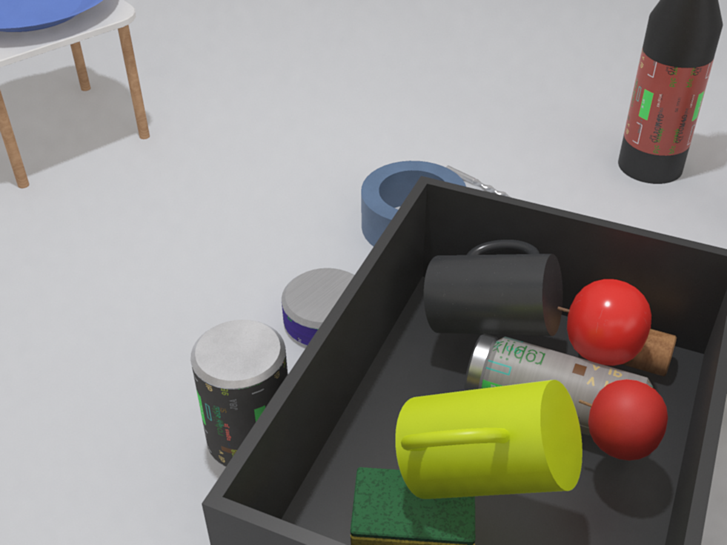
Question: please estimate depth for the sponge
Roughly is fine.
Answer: 67 centimeters.

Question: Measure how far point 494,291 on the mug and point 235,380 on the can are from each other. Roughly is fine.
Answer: 23 centimeters.

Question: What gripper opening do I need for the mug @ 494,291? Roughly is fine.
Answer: 12 centimeters.

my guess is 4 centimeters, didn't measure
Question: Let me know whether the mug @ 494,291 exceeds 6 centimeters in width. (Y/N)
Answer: Y.

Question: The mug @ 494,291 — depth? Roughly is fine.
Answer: 76 centimeters.

